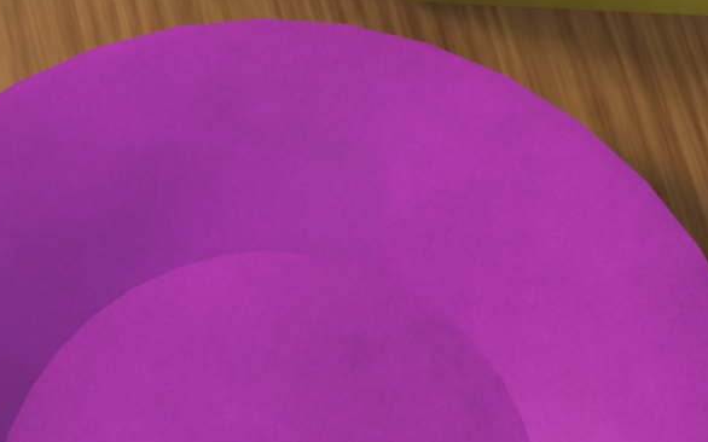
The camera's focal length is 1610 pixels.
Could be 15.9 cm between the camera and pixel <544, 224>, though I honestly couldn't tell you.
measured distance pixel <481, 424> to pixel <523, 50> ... 6.2 cm
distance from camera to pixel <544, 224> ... 23.8 cm
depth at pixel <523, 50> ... 26 cm
